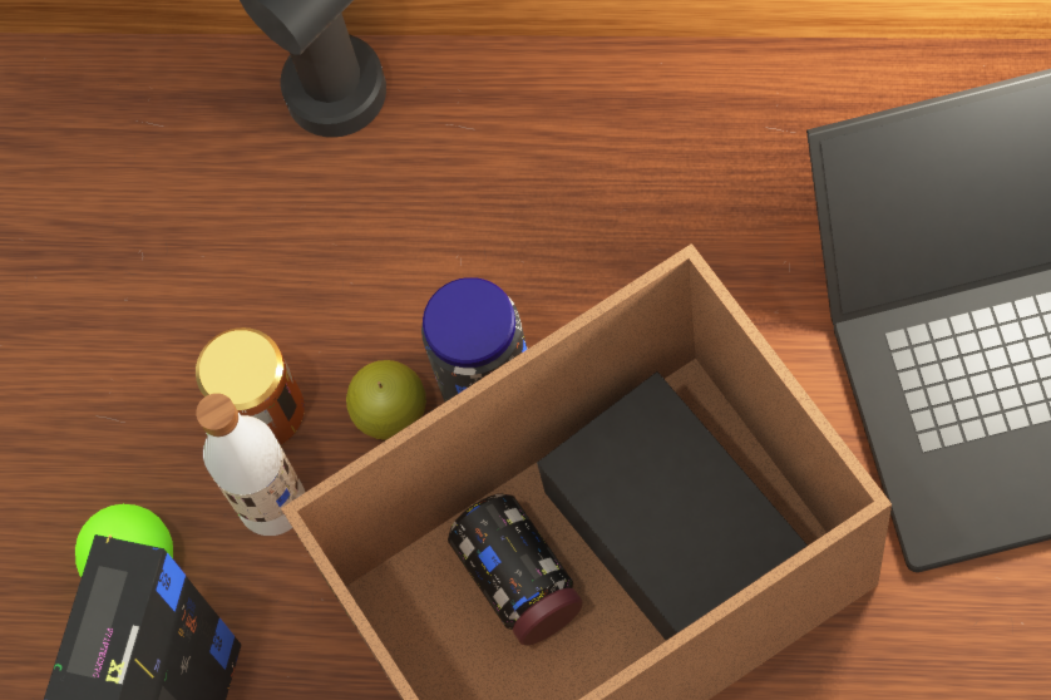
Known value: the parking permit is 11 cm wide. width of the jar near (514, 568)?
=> approximately 6 cm
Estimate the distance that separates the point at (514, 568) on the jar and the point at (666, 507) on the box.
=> approximately 13 cm
